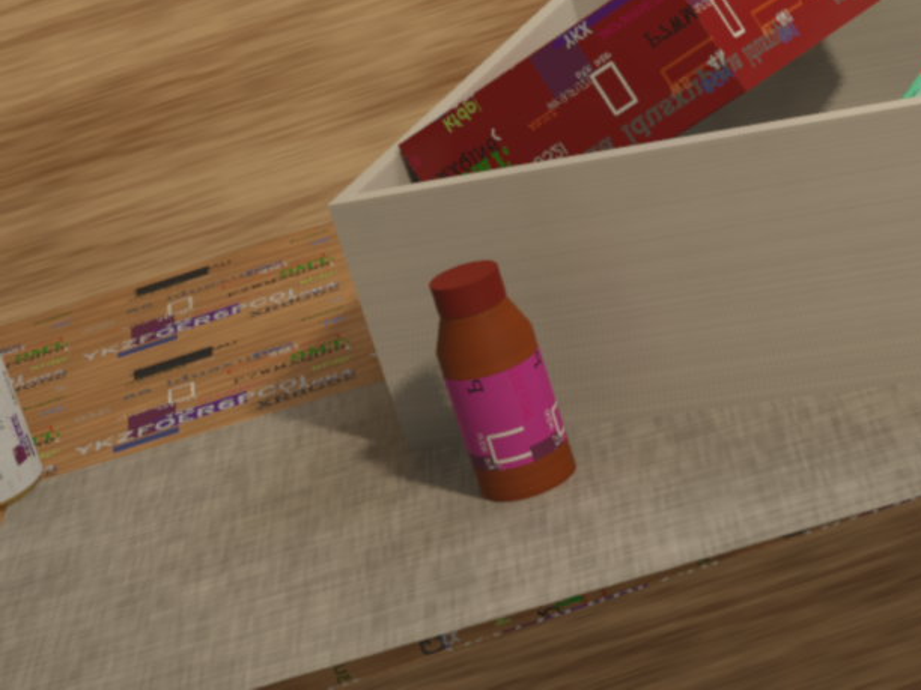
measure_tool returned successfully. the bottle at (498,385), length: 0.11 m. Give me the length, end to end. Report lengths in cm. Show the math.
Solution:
True span = 11.0 cm (from the question)
There's nothing to calculate: the length is 11.0 cm.
